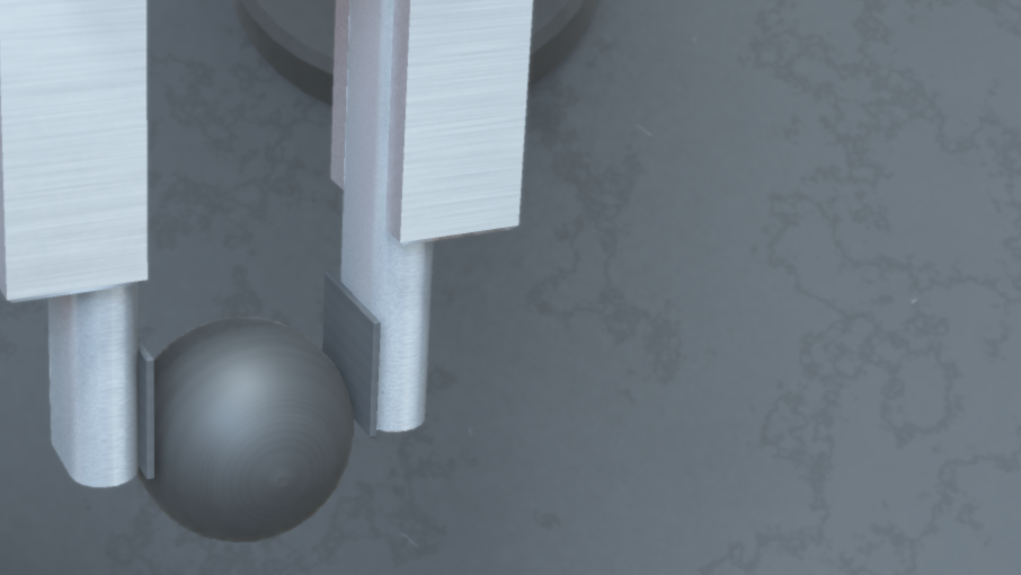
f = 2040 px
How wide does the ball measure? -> 32 mm.
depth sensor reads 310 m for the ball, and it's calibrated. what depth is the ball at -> That 310 m doesn't fit this picture. I'd estimate 312 mm.
